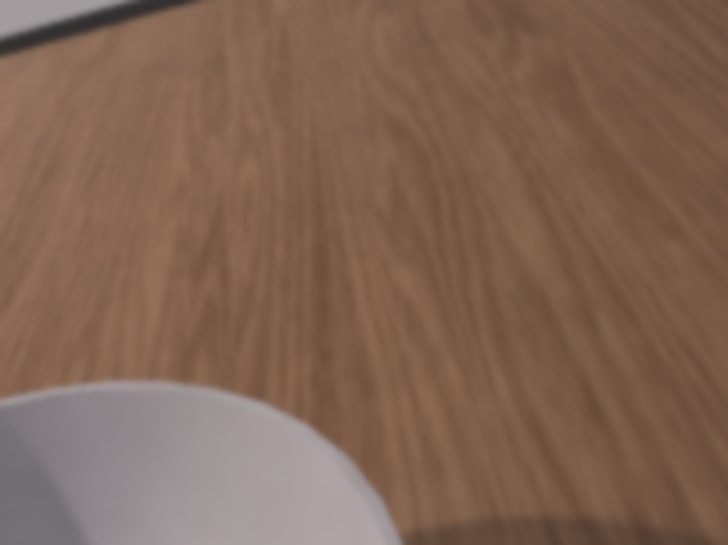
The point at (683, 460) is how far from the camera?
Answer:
32.8 cm.
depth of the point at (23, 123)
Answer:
76.3 cm.
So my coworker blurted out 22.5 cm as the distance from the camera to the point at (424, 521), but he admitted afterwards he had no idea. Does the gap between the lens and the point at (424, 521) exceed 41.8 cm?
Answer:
No.
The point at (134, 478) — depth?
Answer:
29 cm.
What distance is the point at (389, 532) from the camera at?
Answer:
21.9 cm.
